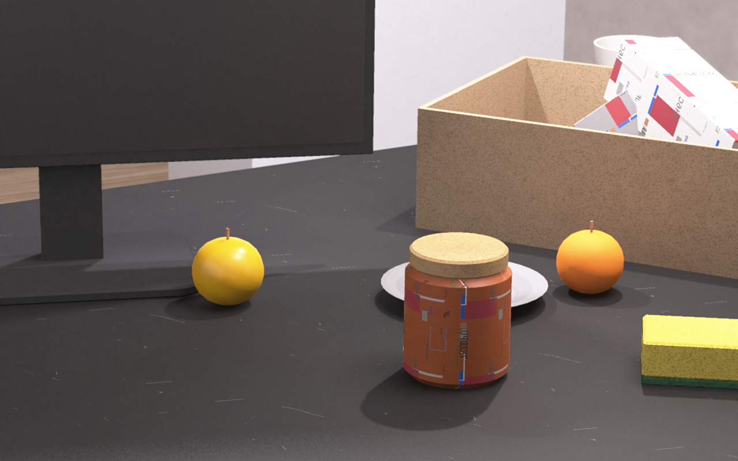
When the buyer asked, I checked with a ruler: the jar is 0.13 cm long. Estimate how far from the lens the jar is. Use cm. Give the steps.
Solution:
0.13 cm can't be right, so I'll go by the picture.
True size ≈ 12.7 cm
Endpoints: (455, 388), (459, 232)
Size in the image = √((459 - 455)² + (388 - 232)²) = 156 px
Focal length ≈ 2160 px
Depth = focal length · true size / size in the image = 2160 · 12.7 / 156 = 175.8 cm
